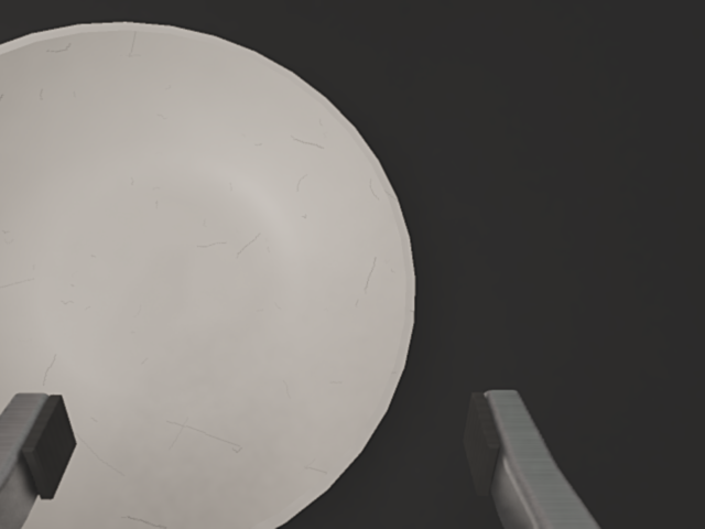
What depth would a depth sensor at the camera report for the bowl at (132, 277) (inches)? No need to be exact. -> 8 inches
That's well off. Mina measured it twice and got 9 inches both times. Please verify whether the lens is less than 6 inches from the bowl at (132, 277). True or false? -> false
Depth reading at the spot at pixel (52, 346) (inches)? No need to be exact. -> 8 inches
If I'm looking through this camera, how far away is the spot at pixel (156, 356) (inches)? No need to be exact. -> 9 inches
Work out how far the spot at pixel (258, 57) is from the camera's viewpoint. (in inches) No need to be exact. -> 9 inches
